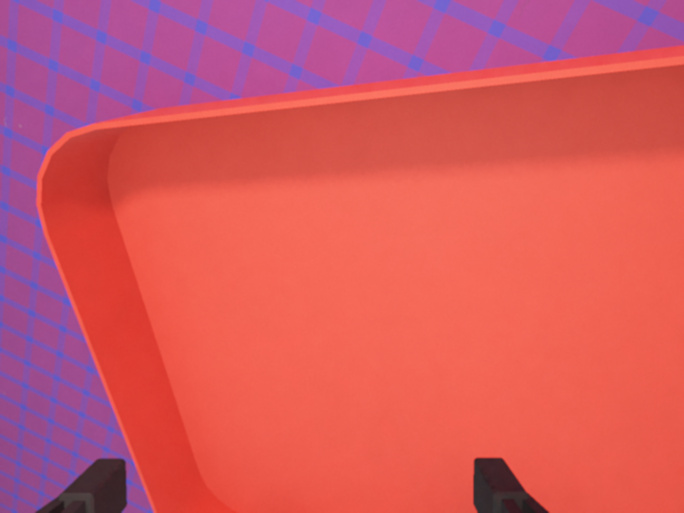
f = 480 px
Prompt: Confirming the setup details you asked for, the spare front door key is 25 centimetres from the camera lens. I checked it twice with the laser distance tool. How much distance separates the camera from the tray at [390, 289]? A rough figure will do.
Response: 22 centimetres

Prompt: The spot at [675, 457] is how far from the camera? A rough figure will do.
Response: 22 centimetres

